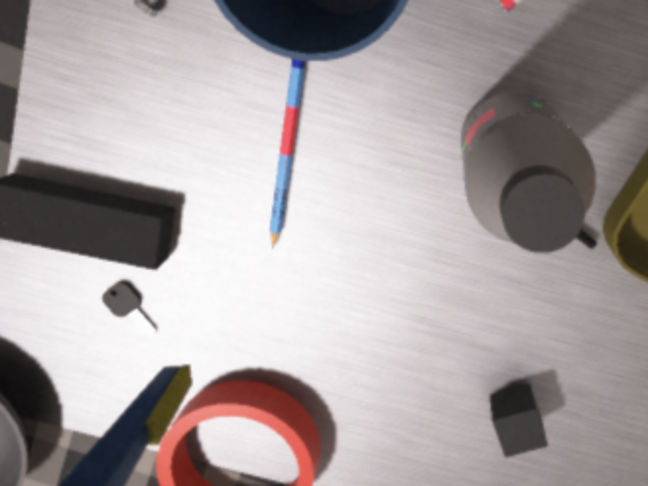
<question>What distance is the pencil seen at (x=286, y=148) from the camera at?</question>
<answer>36.7 centimeters</answer>
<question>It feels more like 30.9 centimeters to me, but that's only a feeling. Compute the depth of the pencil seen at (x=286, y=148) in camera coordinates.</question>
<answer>36.7 centimeters</answer>
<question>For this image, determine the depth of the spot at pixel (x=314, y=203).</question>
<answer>38.3 centimeters</answer>
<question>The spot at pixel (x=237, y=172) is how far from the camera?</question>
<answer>38.4 centimeters</answer>
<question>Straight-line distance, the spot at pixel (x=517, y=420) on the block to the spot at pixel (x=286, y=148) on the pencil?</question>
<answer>20.2 centimeters</answer>
